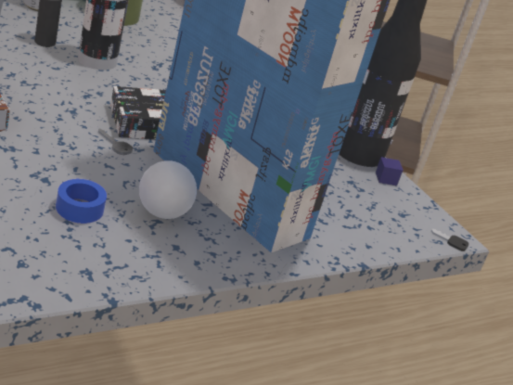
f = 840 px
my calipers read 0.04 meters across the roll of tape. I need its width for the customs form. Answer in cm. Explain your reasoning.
True size ≈ 4.0 cm, as given
No estimate is needed, so the answer is 4.0 cm.
